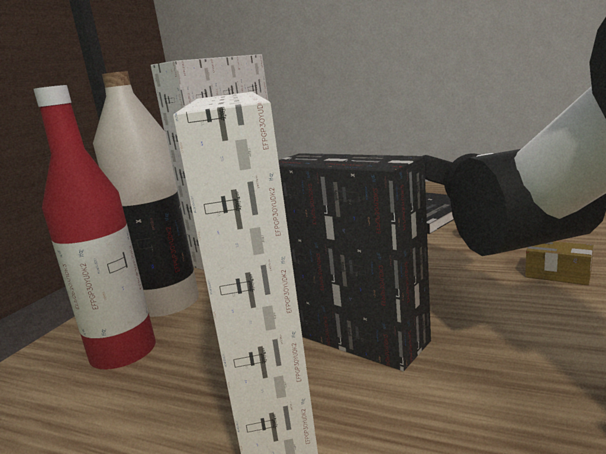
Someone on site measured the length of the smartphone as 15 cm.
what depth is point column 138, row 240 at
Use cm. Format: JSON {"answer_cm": 59.6}
